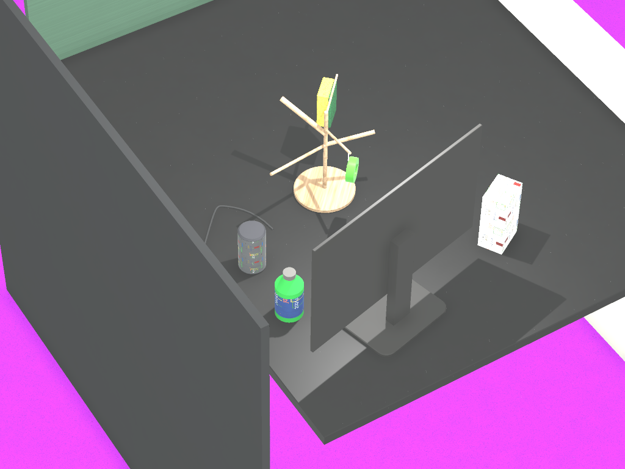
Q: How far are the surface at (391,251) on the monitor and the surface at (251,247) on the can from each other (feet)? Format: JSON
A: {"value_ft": 1.2}
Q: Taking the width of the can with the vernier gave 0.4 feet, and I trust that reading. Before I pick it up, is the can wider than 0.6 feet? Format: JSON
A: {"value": false}
